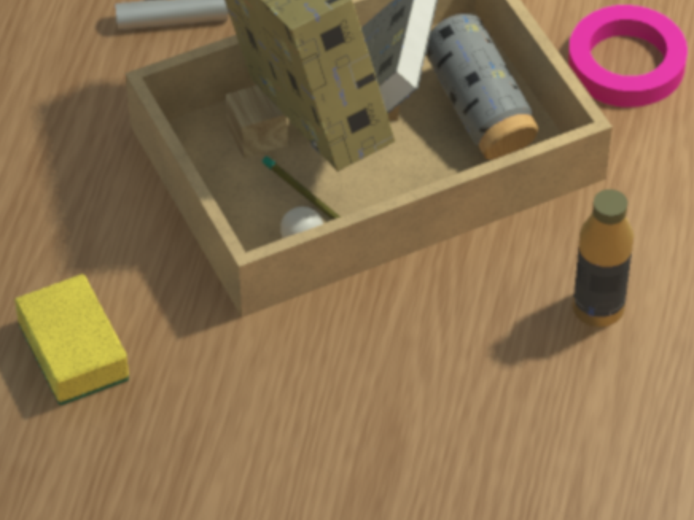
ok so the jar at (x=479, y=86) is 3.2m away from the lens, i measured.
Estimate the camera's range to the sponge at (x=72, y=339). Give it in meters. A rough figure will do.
That's 3m.
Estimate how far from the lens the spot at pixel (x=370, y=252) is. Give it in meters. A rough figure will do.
That's 3.1m.
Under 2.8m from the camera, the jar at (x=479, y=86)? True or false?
False.
